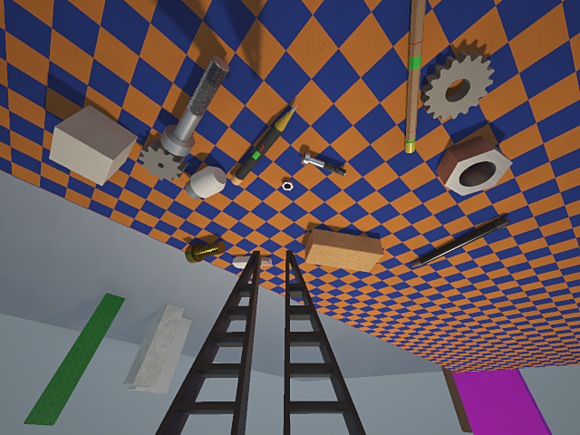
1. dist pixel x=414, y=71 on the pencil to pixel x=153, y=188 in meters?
0.249 m.
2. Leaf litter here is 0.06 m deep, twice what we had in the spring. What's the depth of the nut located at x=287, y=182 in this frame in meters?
0.216 m.
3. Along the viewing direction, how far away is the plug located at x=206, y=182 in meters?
0.199 m.
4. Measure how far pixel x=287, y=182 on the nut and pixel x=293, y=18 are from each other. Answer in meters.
0.118 m.
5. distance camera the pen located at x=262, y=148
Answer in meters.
0.186 m.
